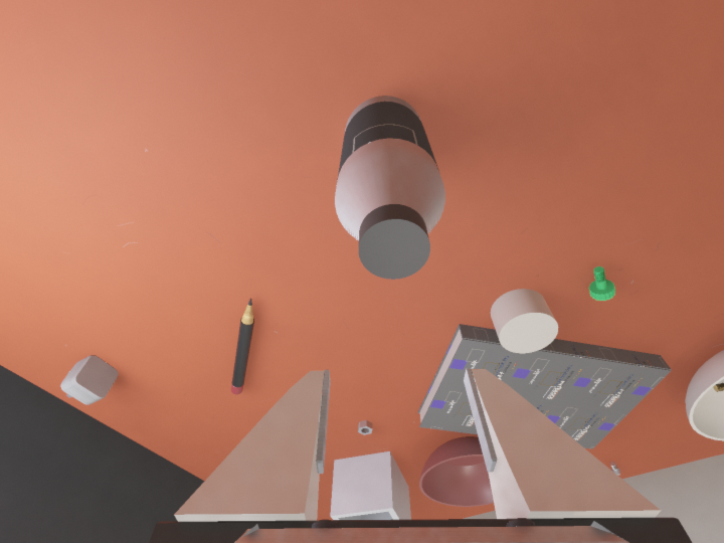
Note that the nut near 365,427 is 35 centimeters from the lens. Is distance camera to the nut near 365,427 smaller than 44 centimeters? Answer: yes
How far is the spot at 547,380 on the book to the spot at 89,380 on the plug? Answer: 33.5 centimeters
